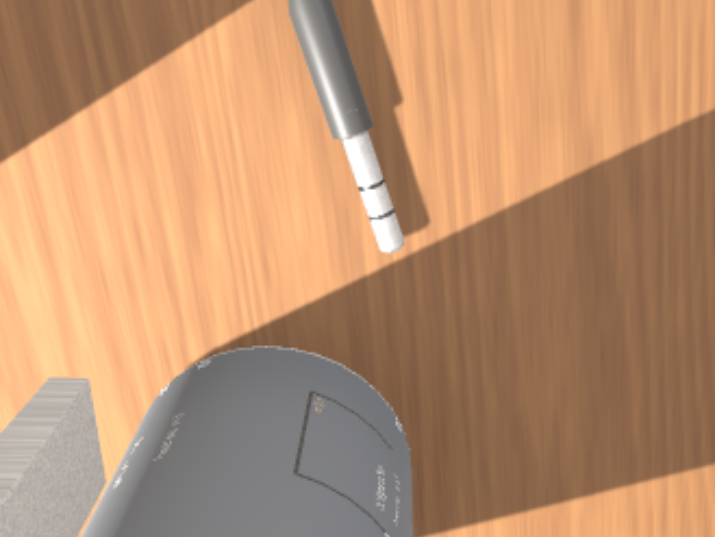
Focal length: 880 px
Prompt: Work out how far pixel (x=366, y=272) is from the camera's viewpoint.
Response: 8.8 inches

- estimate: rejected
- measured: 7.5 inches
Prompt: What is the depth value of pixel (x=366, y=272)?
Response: 7.5 inches

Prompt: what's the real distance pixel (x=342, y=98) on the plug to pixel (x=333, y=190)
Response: 0.9 inches

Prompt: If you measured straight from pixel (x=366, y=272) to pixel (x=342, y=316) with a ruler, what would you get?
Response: 0.5 inches

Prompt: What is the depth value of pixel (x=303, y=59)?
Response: 6.9 inches

